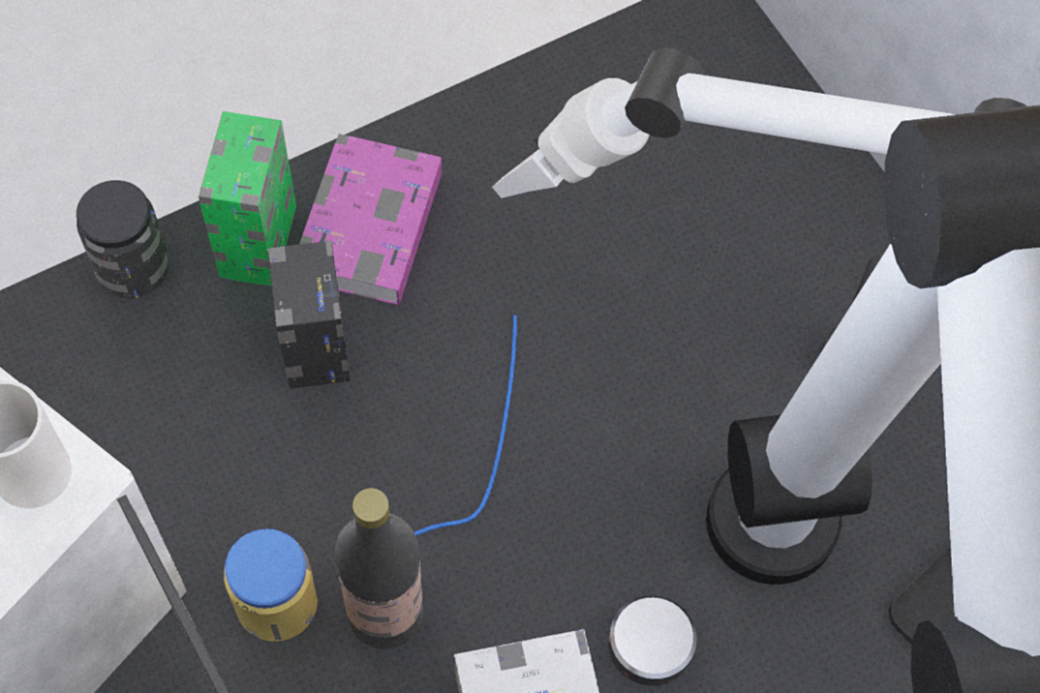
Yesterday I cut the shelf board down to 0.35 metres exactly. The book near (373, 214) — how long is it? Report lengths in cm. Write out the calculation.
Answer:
Depth ≈ 185.6 cm
Edge pixels: (343, 291), (391, 145)
Size in the image = √((391 - 343)² + (291 - 145)²) = 154 px
Focal length ≈ 1690 px
Real size = depth × size in the image / focal length = 185.6 × 154 / 1690 = 16.9 cm
